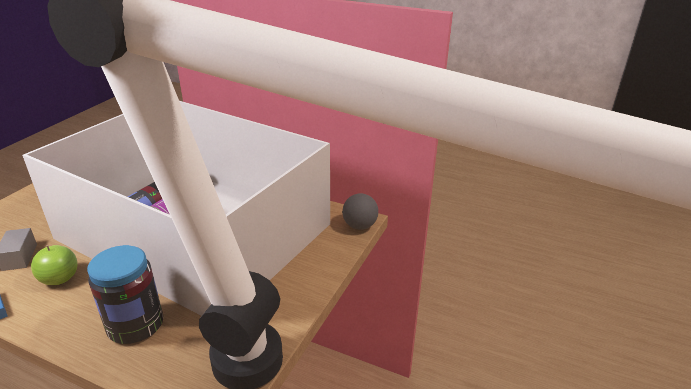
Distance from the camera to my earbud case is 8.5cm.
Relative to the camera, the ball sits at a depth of 90.9cm.
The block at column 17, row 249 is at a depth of 83.5cm.
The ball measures 6.4cm across.
